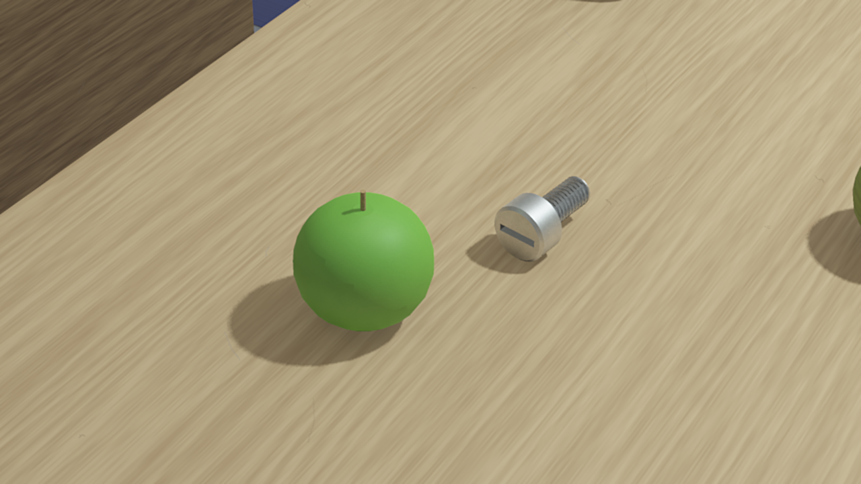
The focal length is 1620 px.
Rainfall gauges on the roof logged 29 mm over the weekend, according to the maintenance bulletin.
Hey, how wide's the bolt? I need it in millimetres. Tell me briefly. Roughly 27 millimeters.
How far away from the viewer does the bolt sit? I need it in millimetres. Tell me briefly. Estimated at 772 millimeters.
